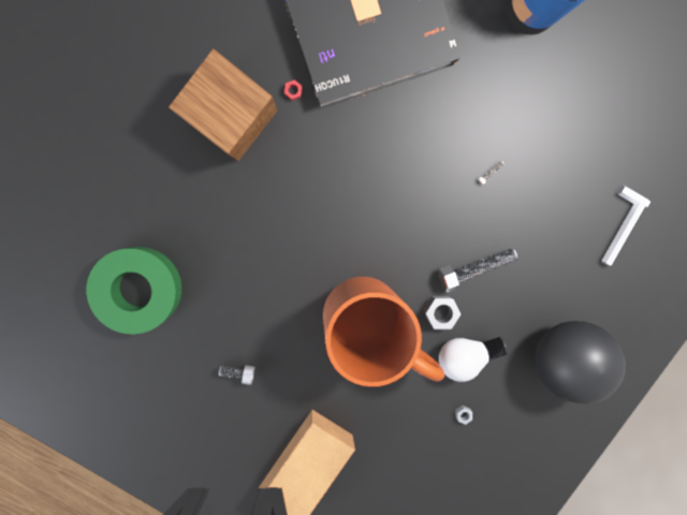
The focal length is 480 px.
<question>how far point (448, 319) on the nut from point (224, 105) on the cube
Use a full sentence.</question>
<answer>From point (448, 319) on the nut to point (224, 105) on the cube it is 24.7cm.</answer>
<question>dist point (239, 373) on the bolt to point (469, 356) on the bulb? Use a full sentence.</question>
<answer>As the crow flies, point (239, 373) on the bolt to point (469, 356) on the bulb is 19cm.</answer>
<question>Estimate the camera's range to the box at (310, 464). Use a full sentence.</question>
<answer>The range from the camera to the box at (310, 464) is 39.5cm.</answer>
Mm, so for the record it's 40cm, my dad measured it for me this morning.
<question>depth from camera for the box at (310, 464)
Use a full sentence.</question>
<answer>The camera is separated from the box at (310, 464) by 40cm.</answer>
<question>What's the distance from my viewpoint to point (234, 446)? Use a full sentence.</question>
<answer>Along the camera's viewing axis, point (234, 446) is 42.4cm out.</answer>
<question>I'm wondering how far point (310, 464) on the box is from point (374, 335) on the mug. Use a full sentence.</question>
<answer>The straight-line distance between point (374, 335) on the mug and point (310, 464) on the box is 11.8cm.</answer>
